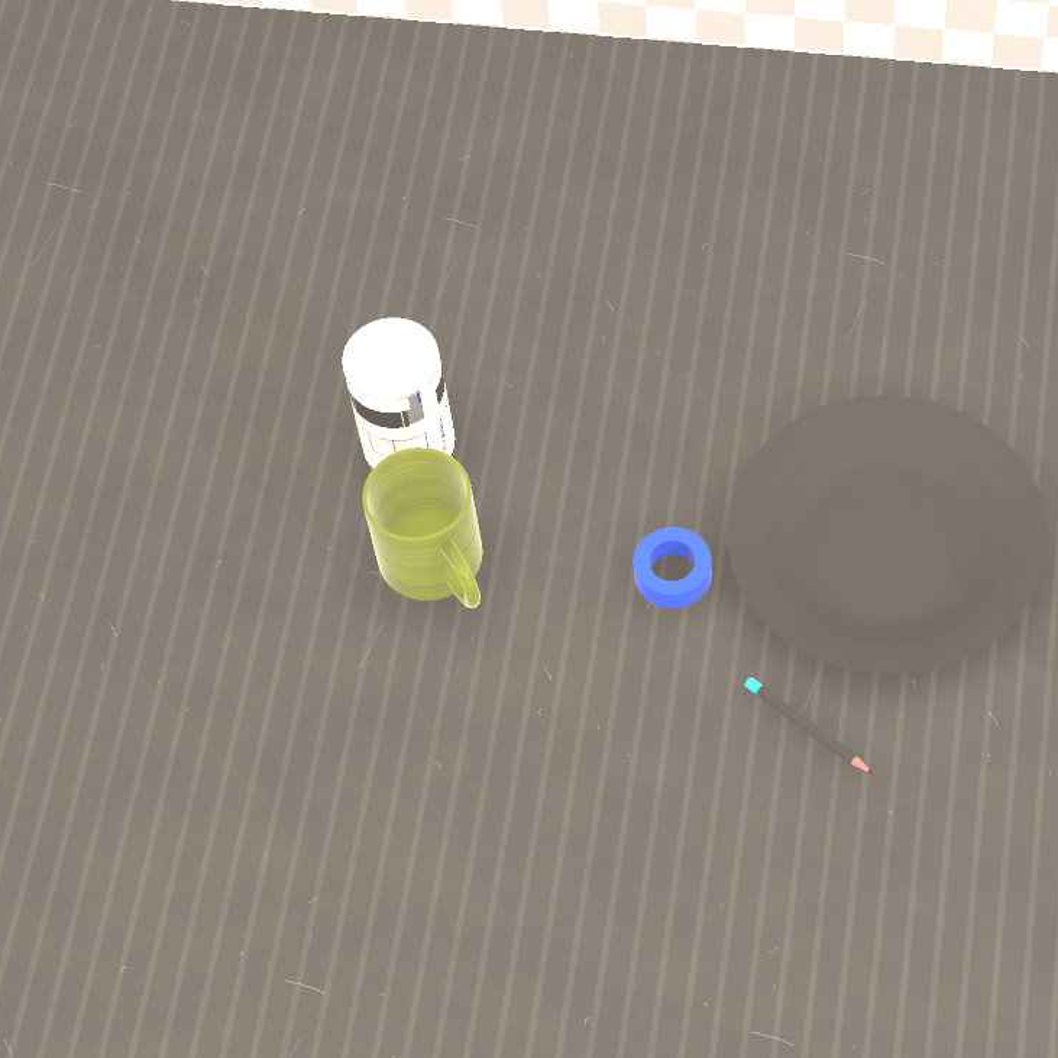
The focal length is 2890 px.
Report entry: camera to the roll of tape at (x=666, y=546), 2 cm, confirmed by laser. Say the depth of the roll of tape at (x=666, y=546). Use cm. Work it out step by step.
2 cm can't be right, so I'll go by the picture.
True span ≈ 5.3 cm
Endpoints: (634, 567), (711, 567)
Span in pixels = 711 - 634 = 77 px
Depth = focal length × true span / span in pixels = 2890 × 5.3 / 77 = 198.9 cm
